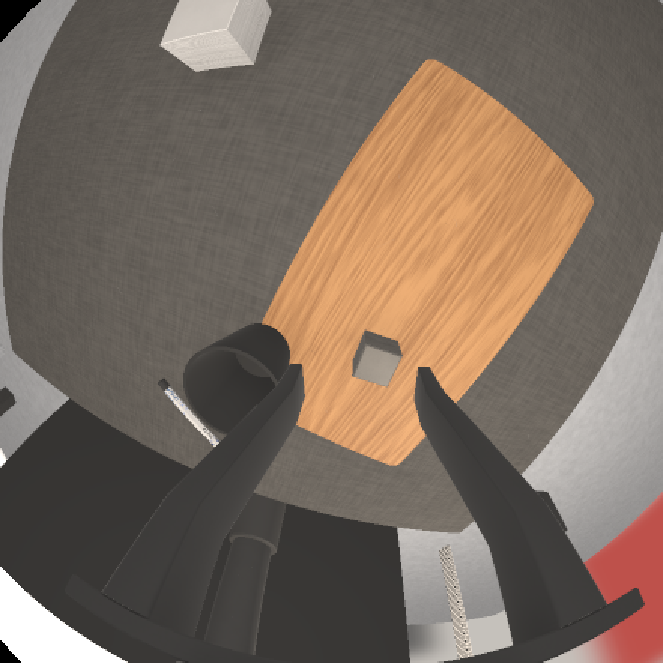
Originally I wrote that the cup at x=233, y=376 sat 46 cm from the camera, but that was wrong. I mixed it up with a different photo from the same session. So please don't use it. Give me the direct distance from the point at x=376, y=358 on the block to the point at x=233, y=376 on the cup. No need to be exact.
about 14 cm
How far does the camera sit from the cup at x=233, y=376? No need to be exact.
about 26 cm
